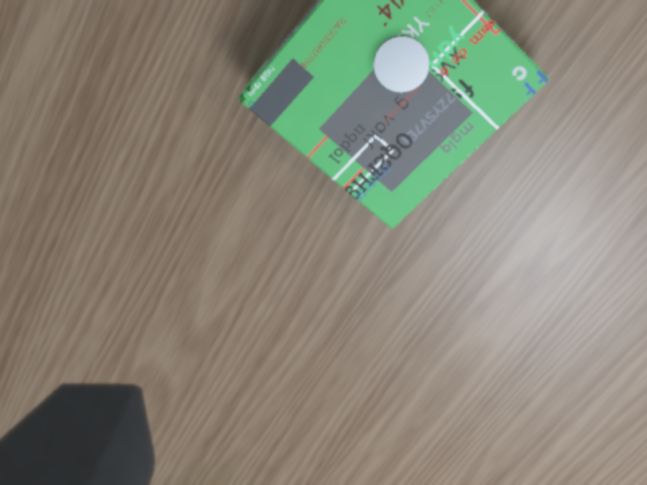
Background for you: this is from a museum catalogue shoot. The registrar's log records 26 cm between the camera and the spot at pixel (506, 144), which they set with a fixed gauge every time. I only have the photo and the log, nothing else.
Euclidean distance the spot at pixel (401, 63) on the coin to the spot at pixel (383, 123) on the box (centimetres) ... 2.1
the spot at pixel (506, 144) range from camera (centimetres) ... 26
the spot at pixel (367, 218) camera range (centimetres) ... 27.8
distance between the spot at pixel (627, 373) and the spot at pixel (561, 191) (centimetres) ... 9.7
